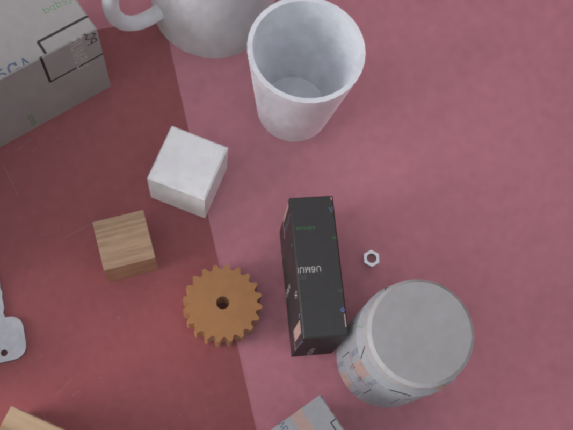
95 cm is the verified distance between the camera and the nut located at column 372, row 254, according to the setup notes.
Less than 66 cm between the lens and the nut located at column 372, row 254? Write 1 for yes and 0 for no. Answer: 0
